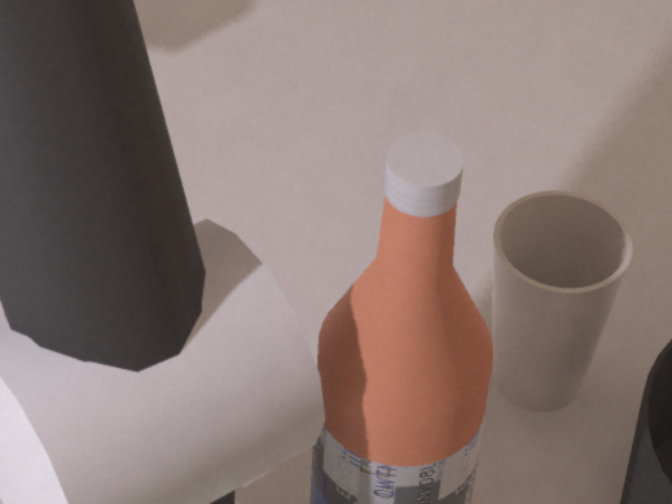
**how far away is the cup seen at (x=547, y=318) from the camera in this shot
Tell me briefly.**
Roughly 38.5 inches from the viewpoint.

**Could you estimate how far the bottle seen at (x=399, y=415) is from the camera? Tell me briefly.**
The camera is 31.8 inches from the bottle seen at (x=399, y=415).

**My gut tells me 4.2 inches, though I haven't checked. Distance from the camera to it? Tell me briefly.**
That's 31.8 inches.

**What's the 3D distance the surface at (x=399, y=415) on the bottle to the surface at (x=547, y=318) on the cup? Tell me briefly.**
Around 7.5 inches, point to point.

